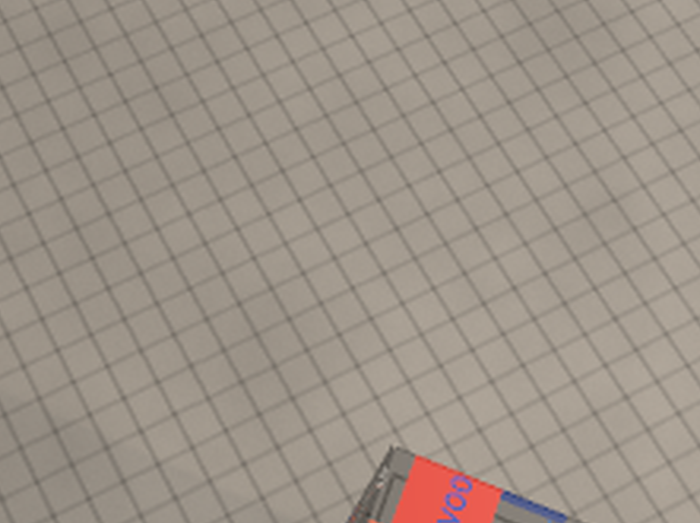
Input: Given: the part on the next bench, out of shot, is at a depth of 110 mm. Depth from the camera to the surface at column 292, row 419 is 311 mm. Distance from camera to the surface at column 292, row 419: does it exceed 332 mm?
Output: No
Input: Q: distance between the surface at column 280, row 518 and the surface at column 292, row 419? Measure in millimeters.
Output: 21 mm
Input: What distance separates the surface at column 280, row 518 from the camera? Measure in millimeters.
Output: 303 mm
